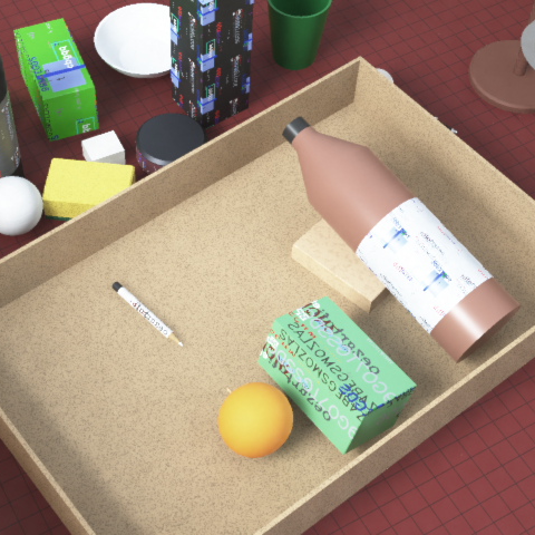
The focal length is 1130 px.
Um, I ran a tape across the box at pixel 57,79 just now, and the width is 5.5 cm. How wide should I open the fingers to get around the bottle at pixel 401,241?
6.2 cm
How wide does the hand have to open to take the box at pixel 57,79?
5.5 cm
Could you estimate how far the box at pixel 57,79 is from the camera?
97 cm
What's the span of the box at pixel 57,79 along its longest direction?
10.5 cm
